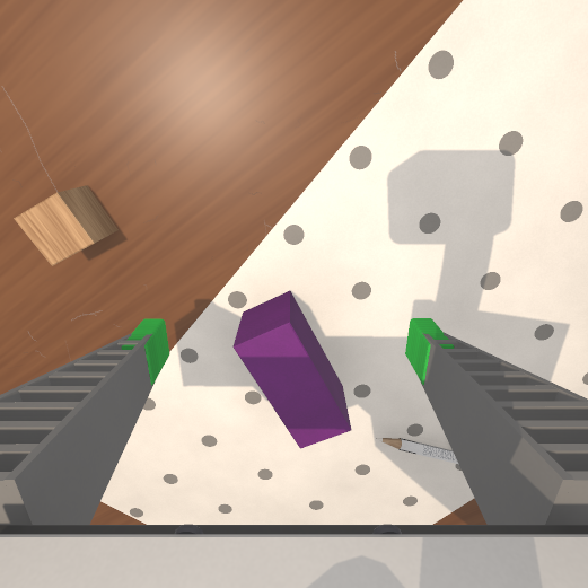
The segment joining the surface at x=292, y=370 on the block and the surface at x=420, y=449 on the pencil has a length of 0.112m.
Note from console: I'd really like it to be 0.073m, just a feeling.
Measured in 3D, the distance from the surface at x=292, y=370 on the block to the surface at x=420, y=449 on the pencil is 0.112m.
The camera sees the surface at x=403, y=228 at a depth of 0.166m.
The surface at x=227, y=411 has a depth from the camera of 0.211m.
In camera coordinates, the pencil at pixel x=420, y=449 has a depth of 0.214m.
